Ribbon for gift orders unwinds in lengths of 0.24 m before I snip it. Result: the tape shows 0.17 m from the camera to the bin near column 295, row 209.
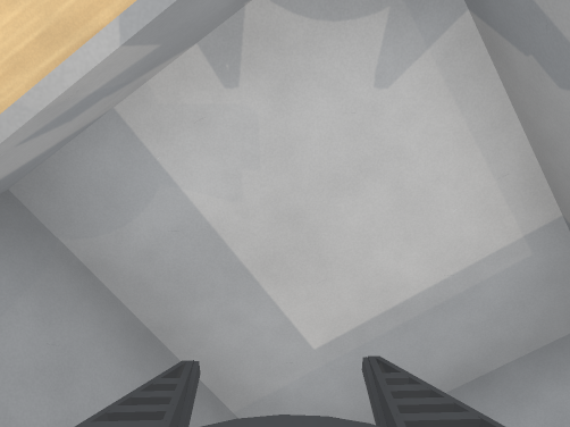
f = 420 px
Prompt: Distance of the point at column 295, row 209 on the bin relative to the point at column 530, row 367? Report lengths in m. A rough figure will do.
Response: 0.13 m

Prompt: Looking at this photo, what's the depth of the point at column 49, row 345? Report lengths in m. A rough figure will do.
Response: 0.14 m

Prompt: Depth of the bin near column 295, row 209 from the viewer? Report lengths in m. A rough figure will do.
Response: 0.17 m

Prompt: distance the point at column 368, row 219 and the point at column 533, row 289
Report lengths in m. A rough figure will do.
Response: 0.08 m

